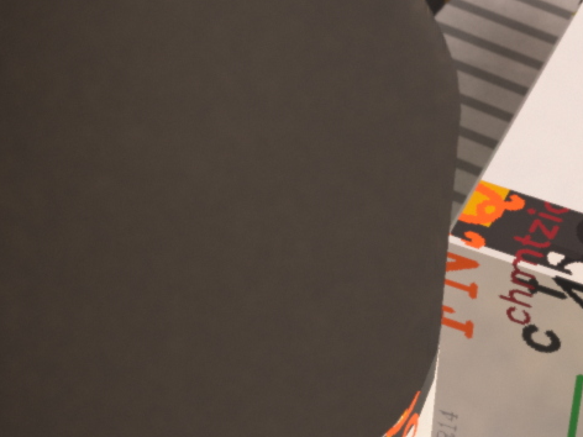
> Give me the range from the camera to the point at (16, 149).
Maybe 32.2 cm.
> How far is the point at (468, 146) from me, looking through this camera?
Somewhere near 61.5 cm.
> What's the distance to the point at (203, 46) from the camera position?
Around 31.6 cm.
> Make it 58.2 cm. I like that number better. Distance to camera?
Its depth is about 31.6 cm.
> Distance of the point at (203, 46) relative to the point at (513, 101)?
I get 31.4 cm.
